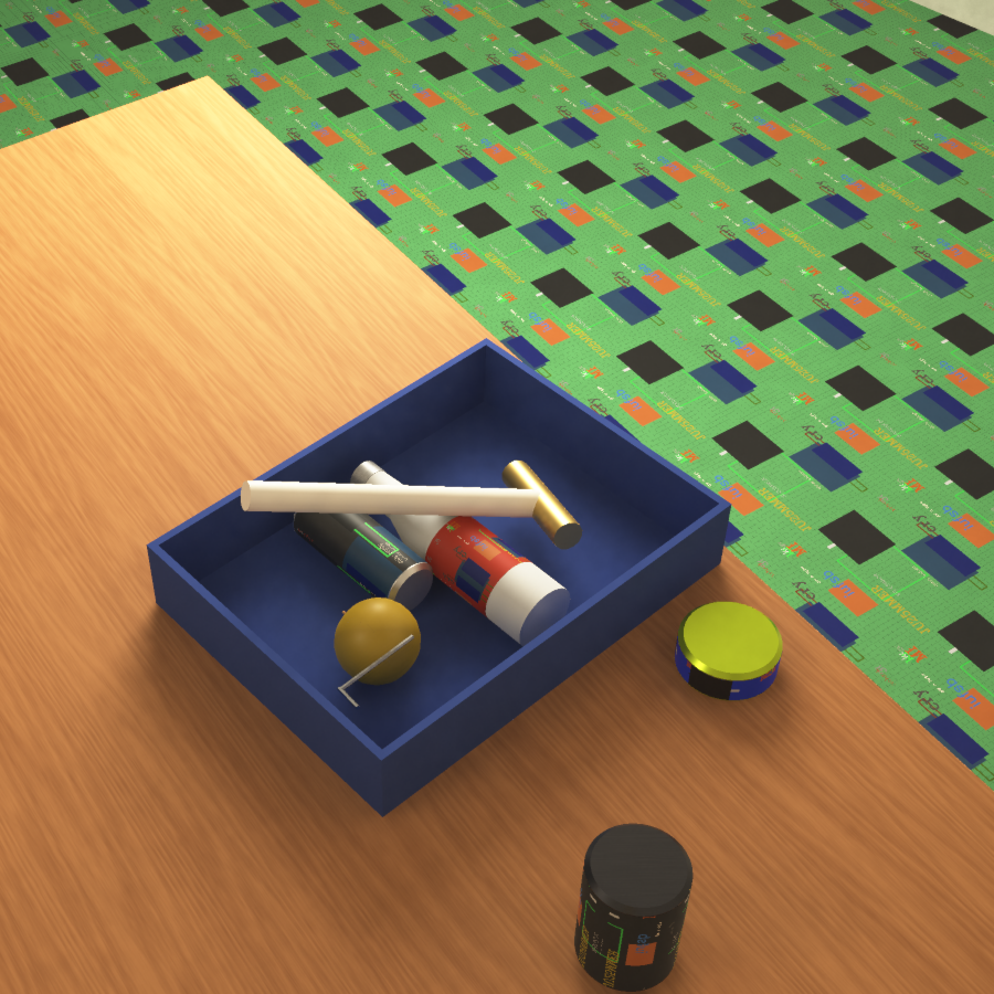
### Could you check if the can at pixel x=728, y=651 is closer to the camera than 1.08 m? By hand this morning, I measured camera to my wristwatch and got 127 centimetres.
no

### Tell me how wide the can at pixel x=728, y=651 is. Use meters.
0.08

